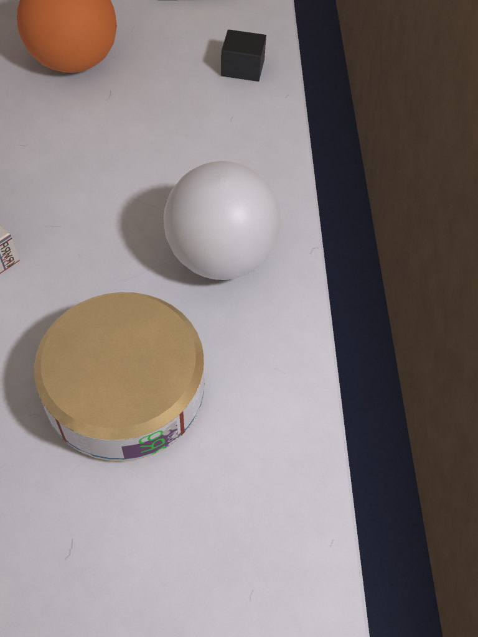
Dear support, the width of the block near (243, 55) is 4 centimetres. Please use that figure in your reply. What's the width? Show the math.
True span = 4.0 cm, as given
Answer: 4.0 cm
